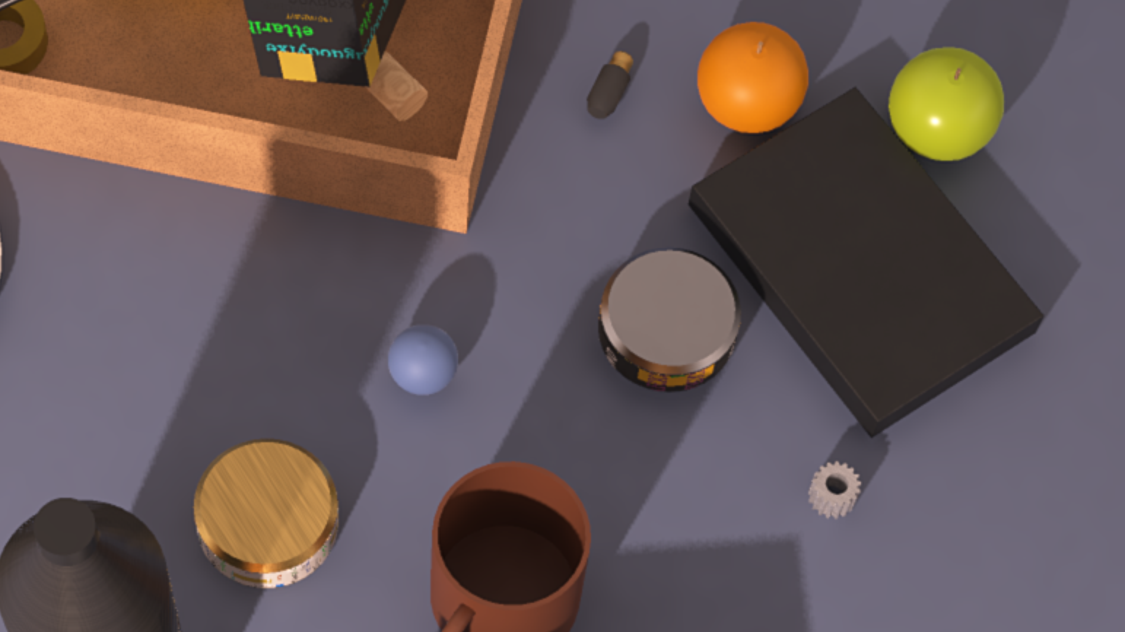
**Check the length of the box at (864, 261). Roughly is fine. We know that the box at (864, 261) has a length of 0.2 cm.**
It looks closer to 0.2 metres, so I'd double-check that 0.2 cm.

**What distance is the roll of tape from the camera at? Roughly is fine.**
1.8 metres

